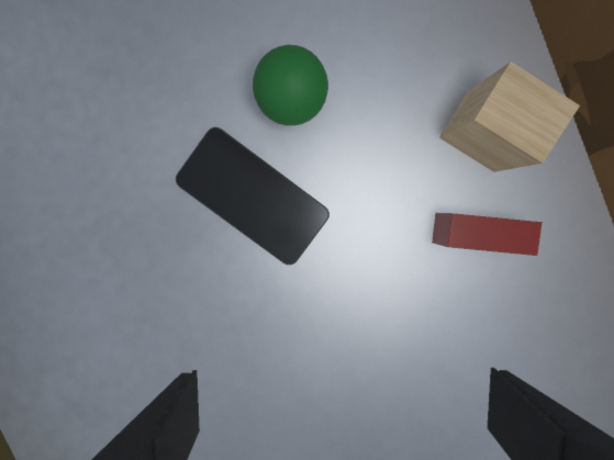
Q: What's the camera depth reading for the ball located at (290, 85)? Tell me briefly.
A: Somewhere near 309 mm.
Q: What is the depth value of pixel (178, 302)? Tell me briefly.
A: Estimated at 385 mm.
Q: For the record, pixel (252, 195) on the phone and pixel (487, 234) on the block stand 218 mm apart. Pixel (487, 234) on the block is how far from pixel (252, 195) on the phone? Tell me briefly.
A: 218 mm
